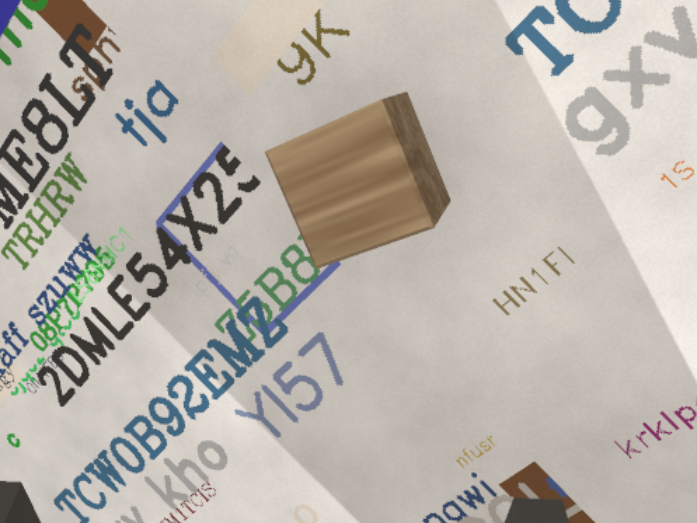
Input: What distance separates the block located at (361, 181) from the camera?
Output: 0.191 m
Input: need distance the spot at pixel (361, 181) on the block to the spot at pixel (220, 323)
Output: 0.108 m
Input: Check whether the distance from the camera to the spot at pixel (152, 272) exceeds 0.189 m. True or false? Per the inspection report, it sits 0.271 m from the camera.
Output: true
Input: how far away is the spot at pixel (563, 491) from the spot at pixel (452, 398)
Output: 0.053 m
